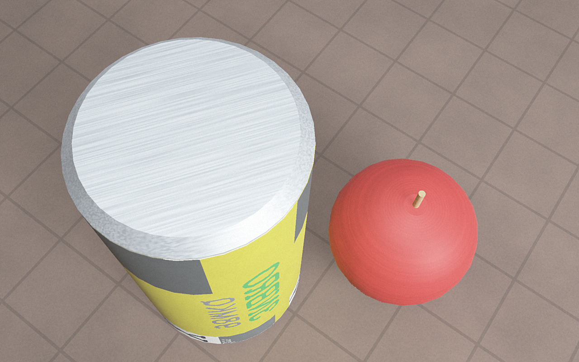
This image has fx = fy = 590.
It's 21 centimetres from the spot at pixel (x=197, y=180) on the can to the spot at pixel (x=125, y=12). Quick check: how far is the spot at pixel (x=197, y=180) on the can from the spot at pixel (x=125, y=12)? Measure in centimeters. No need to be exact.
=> 21 centimetres.
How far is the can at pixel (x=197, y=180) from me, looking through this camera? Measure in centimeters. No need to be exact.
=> ~14 centimetres.
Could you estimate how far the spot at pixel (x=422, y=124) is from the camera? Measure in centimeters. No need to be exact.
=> ~29 centimetres.
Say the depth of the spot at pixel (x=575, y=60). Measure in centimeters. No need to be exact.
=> ~31 centimetres.
